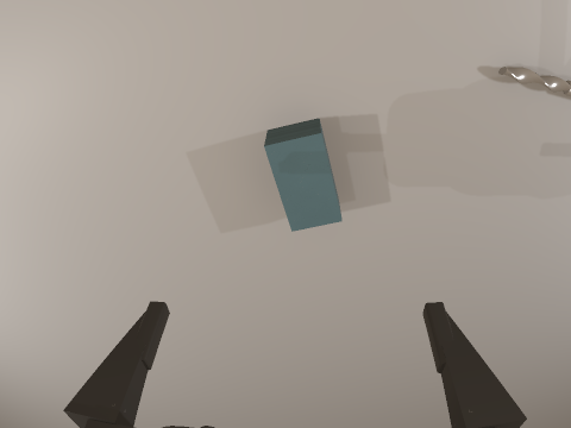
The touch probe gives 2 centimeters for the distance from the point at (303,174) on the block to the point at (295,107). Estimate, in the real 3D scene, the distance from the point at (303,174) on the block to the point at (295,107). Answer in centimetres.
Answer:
2 centimeters, as you mentioned.
